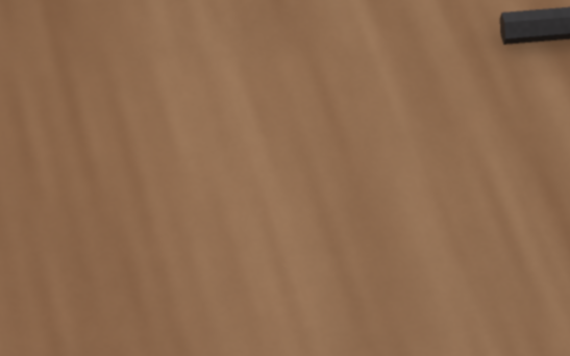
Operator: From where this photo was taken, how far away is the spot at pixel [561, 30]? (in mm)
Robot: 425
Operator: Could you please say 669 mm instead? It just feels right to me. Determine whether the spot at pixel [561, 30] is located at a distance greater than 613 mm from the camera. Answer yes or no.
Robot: No.
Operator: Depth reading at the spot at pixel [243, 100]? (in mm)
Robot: 417
